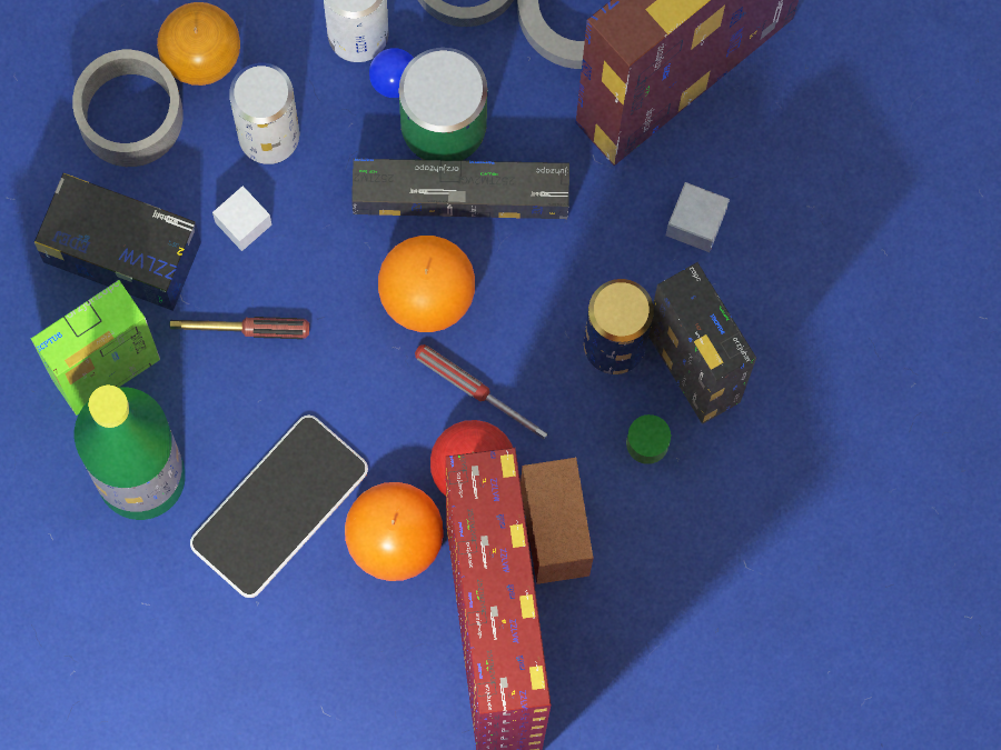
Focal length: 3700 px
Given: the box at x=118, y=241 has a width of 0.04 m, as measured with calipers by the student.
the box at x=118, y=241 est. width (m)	0.04
